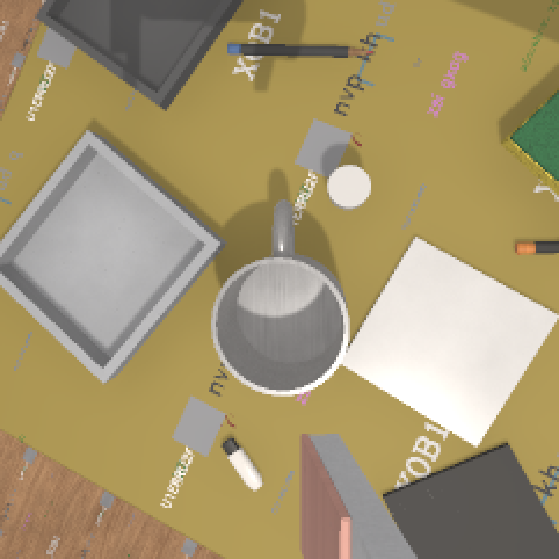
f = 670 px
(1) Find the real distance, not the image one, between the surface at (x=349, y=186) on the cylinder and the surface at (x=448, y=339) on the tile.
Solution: About 0.129 m.
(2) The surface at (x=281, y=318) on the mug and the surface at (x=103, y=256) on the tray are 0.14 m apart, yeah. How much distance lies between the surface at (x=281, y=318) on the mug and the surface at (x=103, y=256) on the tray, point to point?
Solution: 0.14 m.
